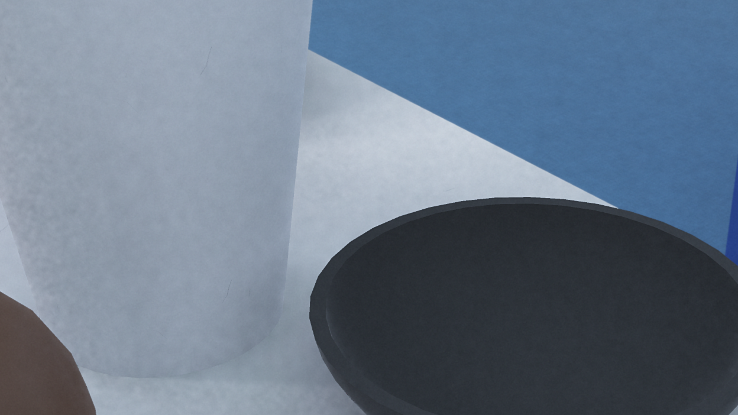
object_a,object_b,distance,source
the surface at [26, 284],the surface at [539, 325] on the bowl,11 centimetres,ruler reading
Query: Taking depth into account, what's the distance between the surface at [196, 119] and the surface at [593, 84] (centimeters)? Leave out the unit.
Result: 194.2
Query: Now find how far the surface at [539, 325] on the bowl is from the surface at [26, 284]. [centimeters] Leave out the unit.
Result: 11
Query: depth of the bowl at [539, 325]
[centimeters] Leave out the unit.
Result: 25.2
